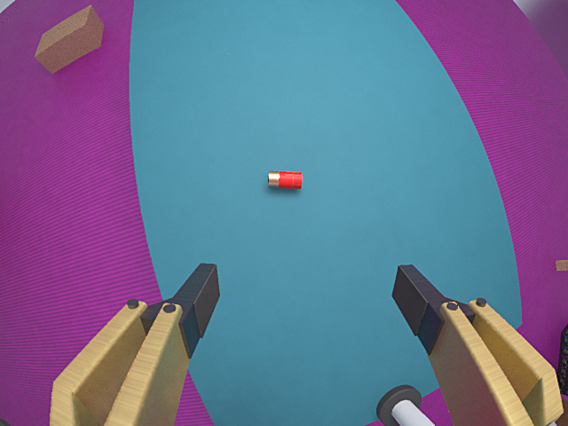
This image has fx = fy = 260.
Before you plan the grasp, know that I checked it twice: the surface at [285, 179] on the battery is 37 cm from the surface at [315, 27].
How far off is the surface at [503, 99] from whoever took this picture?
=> 135.8 cm.
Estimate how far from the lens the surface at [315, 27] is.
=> 46 cm.
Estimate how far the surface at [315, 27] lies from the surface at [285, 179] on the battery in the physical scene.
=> 37 cm.
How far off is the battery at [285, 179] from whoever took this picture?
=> 37.8 cm.
